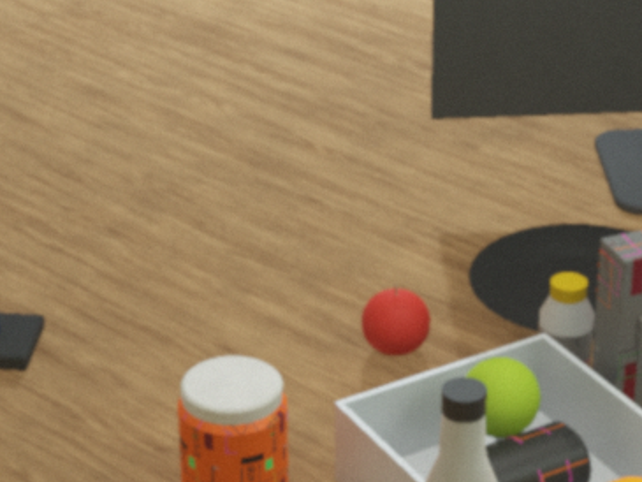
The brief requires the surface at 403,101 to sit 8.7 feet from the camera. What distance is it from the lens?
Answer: Approx. 7.6 feet
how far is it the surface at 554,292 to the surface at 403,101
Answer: Approx. 1.9 feet
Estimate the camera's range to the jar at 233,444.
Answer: Approx. 5.3 feet
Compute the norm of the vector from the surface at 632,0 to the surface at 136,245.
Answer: Approx. 1.7 feet
